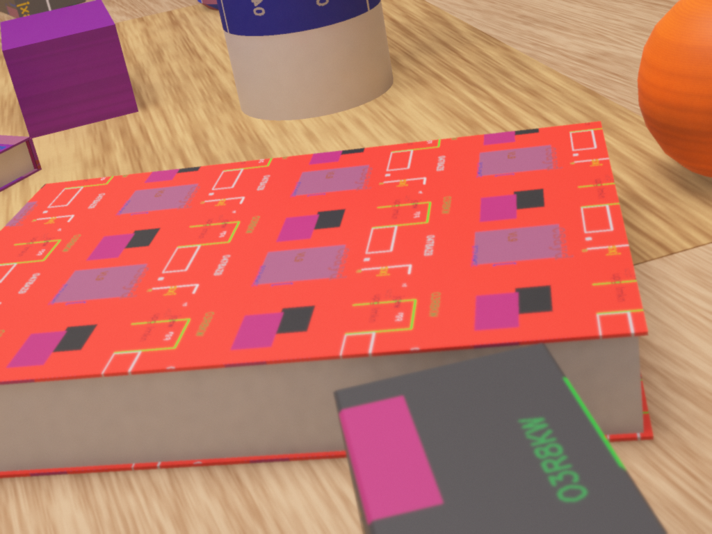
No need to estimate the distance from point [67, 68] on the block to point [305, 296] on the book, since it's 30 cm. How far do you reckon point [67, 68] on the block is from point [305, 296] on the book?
30 cm.
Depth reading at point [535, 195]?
30.1 cm.
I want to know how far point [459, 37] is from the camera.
56.2 cm.
